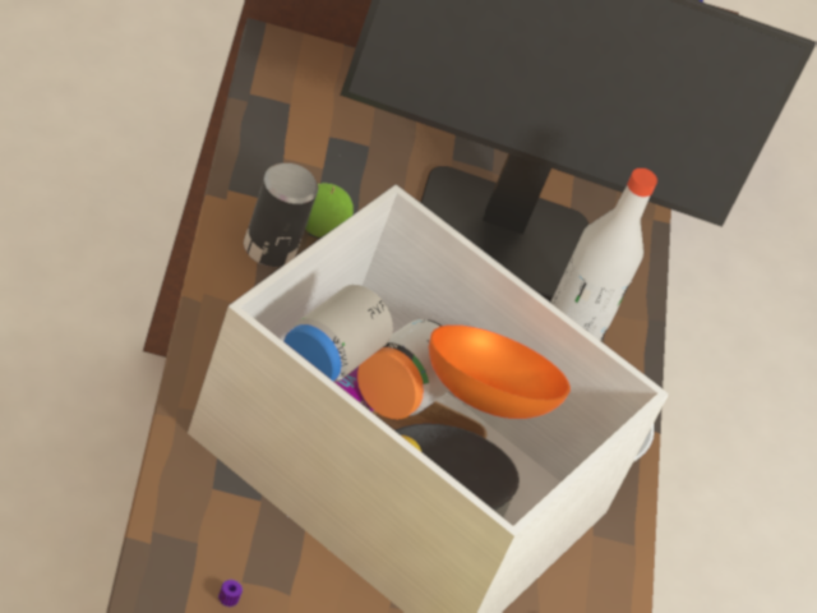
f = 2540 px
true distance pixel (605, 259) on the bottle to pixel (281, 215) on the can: 1.3ft
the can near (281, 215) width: 0.2ft
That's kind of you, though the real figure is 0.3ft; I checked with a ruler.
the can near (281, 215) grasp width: 0.3ft
